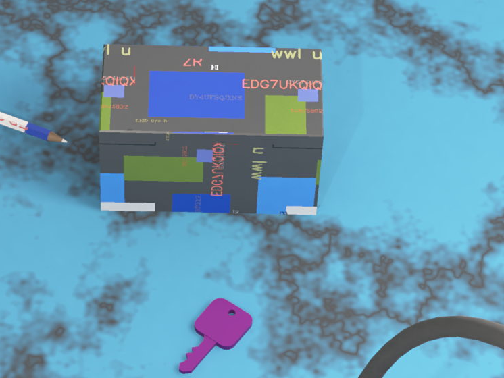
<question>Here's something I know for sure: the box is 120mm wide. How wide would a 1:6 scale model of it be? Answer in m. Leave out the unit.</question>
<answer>0.02</answer>
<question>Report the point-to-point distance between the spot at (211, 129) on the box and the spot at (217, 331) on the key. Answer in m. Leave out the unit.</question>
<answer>0.11</answer>
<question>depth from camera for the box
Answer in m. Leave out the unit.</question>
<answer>1.21</answer>
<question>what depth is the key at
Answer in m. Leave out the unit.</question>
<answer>1.22</answer>
